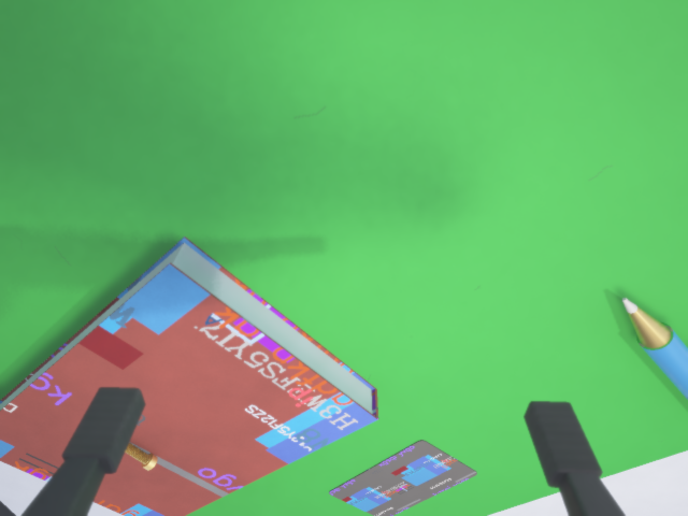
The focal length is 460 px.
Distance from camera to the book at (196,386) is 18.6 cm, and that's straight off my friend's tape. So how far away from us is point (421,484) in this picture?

It's 25.6 cm away.

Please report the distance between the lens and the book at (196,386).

Depth: 18.6 cm.

